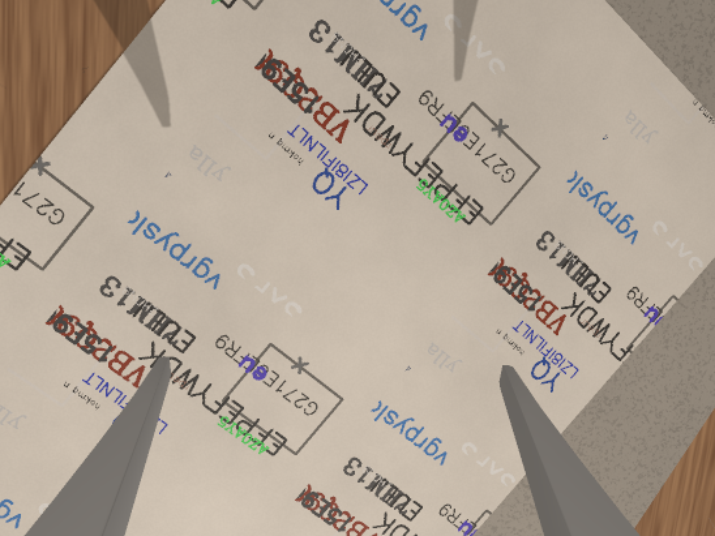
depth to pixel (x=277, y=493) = 252 mm.
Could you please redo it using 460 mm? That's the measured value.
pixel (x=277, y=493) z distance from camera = 460 mm.
